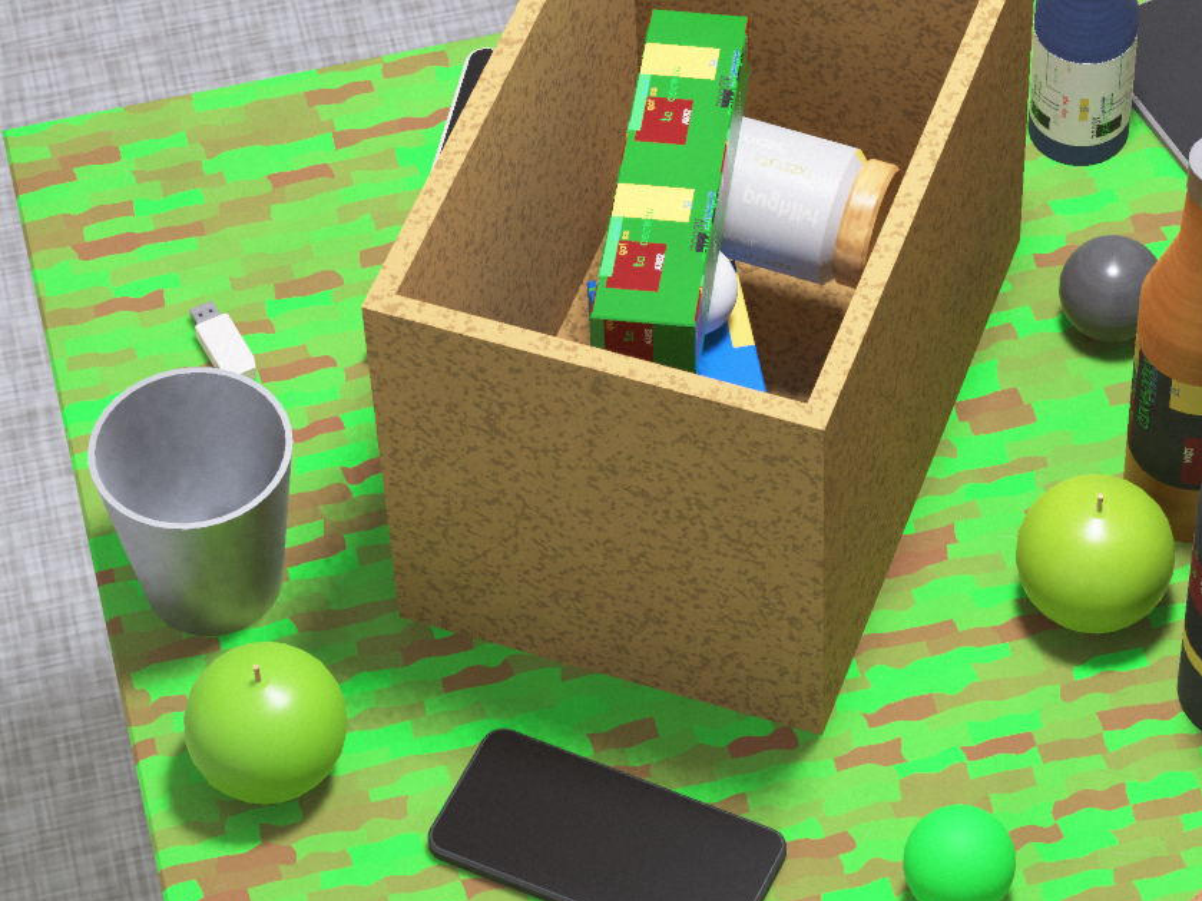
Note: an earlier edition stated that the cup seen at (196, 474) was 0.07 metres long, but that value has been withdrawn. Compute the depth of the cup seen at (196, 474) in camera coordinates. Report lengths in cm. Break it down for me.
Physical size ≈ 11.9 cm
Opposite edges: (156, 373), (264, 612)
Apparent size = √((264 - 156)² + (612 - 373)²) = 262 px
Focal length ≈ 4400 px
Distance from the camera = focal length · physical size / apparent size = 4400 · 11.9 / 262 = 199.8 cm
